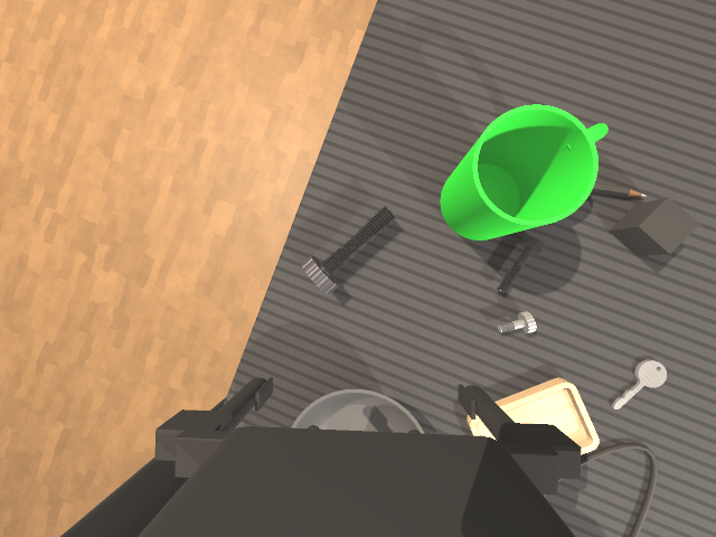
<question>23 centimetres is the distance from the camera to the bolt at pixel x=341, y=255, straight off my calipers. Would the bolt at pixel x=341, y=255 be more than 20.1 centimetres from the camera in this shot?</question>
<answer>yep</answer>
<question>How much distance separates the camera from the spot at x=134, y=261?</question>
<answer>96.6 centimetres</answer>
